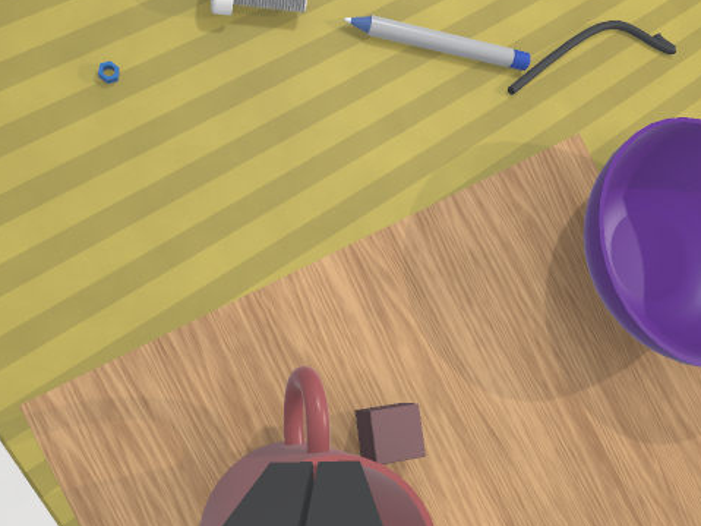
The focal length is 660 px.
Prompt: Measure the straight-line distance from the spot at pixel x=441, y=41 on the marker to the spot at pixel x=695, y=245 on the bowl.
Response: about 22 cm

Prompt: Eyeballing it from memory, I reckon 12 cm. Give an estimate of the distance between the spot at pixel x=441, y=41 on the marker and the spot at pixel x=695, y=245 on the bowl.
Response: about 22 cm

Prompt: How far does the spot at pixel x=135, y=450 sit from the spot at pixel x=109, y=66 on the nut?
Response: about 20 cm

